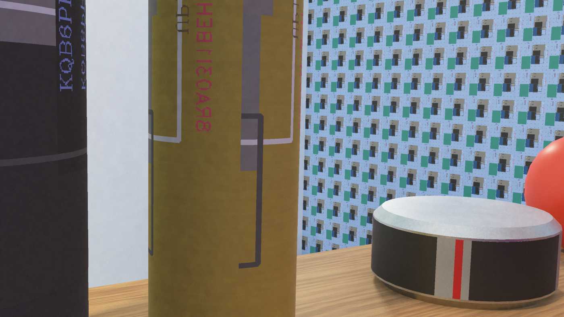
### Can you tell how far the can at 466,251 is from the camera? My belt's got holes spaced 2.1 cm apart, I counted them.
25.6 cm.

